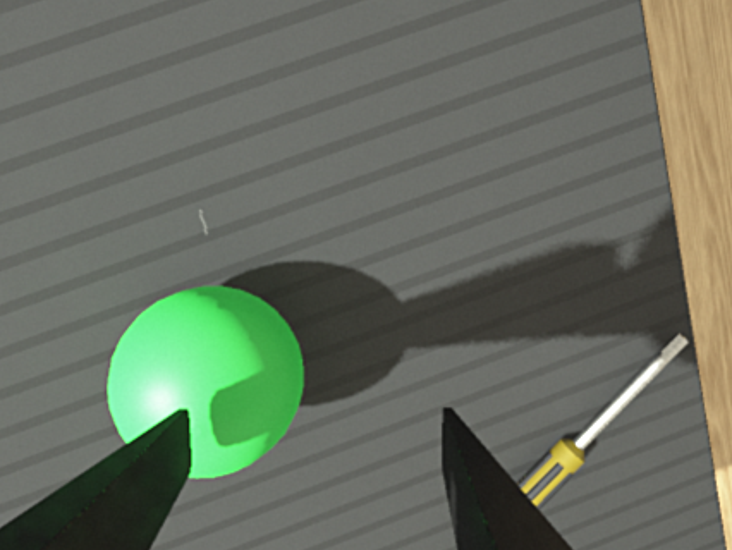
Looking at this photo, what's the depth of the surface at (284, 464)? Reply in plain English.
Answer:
The depth of the surface at (284, 464) is 22cm.
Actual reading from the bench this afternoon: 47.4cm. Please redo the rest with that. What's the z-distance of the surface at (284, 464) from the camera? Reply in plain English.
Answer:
The distance from the camera to the surface at (284, 464) is 47.4cm.
